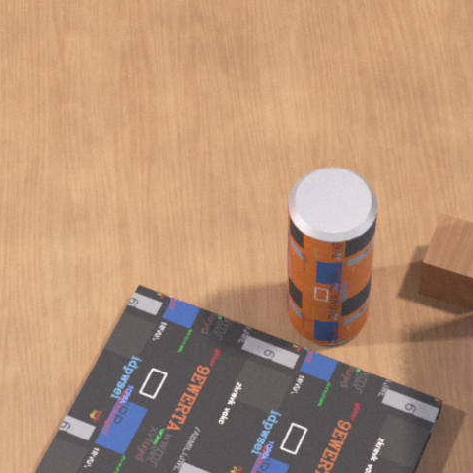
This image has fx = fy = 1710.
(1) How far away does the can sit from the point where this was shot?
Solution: Around 101cm
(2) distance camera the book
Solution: Around 106.8cm
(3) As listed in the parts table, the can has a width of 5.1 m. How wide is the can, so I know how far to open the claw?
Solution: Roughly 5.1cm. The 5.1 m figure must have the wrong number or unit.
